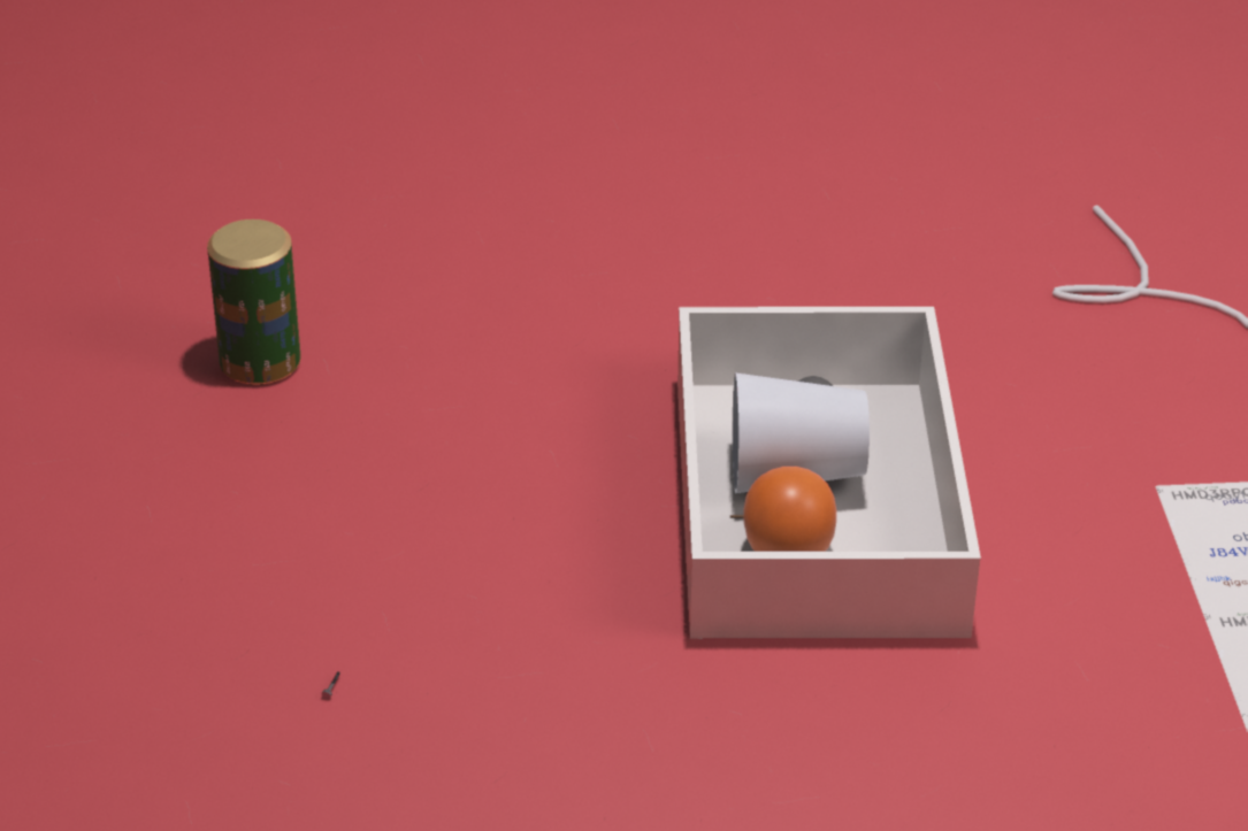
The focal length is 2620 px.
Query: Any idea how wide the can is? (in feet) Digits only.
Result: 0.2
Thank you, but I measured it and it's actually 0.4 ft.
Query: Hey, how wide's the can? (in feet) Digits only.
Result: 0.4
